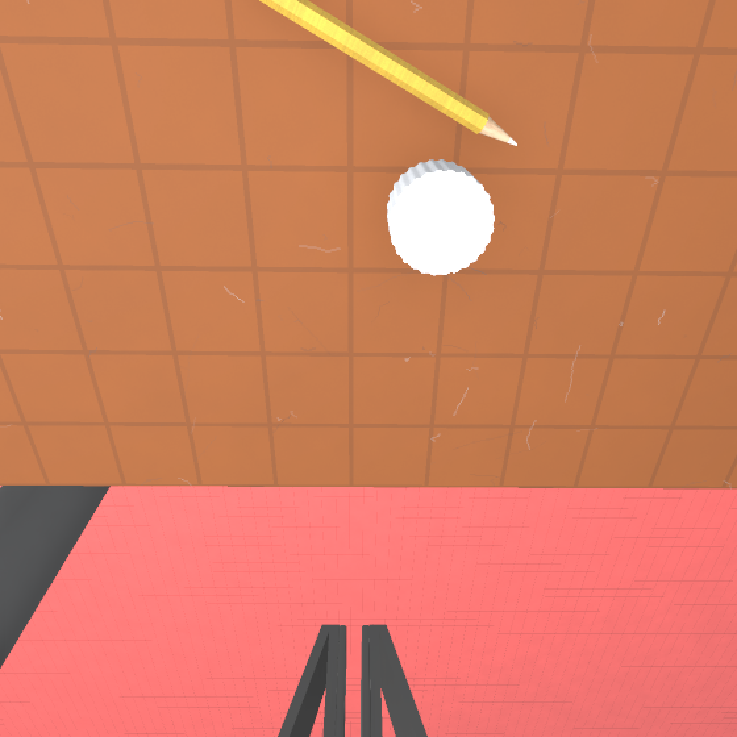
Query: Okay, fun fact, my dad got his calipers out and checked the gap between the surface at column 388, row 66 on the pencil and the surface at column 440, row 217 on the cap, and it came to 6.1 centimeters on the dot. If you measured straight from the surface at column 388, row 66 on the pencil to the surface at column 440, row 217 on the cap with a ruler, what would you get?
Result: 6.1 centimeters
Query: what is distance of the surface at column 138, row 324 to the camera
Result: 26.7 centimeters
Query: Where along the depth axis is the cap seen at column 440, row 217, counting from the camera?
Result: 21.5 centimeters
